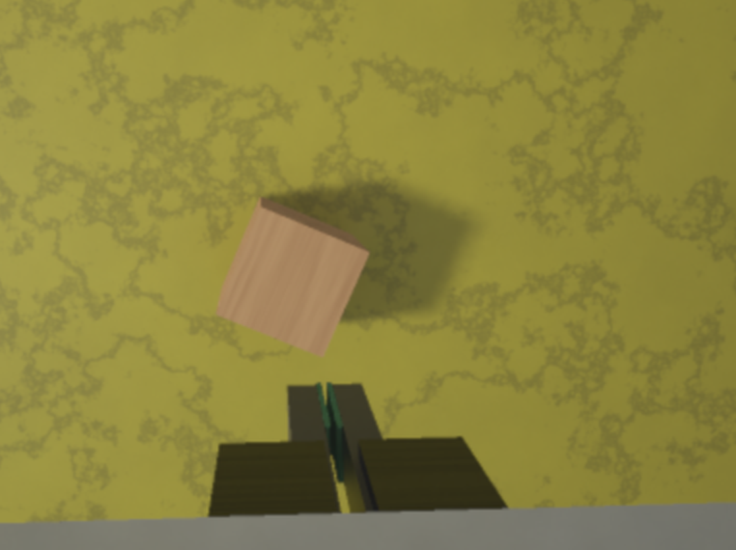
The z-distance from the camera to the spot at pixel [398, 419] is 284 mm.
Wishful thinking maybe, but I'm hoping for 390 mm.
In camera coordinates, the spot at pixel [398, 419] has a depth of 284 mm.
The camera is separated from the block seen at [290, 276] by 219 mm.
